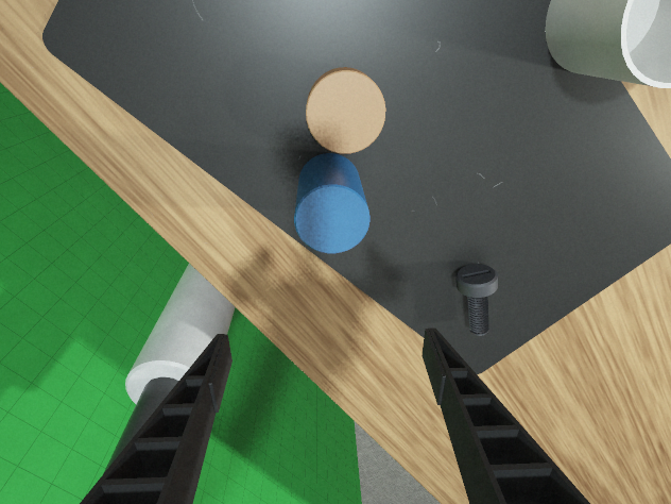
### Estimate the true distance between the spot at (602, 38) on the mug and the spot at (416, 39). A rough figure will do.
I'd say 12 centimetres.

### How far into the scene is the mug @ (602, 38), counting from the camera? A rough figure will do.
I'd estimate 24 centimetres.

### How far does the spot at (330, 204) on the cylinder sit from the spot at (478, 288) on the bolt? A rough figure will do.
Close to 18 centimetres.

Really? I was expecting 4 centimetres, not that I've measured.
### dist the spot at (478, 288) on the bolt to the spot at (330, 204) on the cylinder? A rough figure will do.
Roughly 18 centimetres in a straight line.

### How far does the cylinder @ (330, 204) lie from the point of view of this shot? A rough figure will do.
I'd say 27 centimetres.

